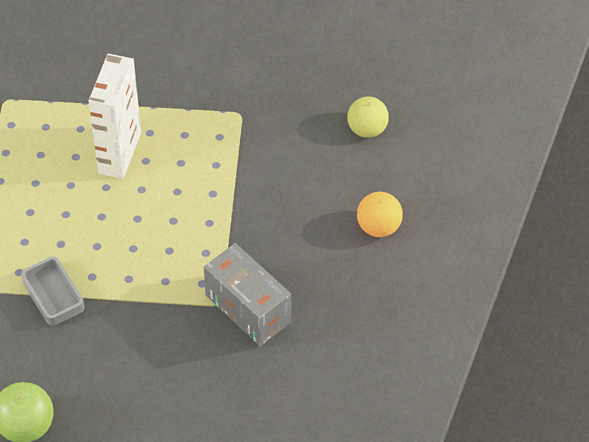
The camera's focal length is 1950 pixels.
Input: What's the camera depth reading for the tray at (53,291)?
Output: 2.82 metres
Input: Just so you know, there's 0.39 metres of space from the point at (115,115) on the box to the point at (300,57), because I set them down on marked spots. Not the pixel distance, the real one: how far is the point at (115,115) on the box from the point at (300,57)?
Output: 0.39 metres
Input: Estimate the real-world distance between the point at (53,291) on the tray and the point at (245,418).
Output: 0.35 metres
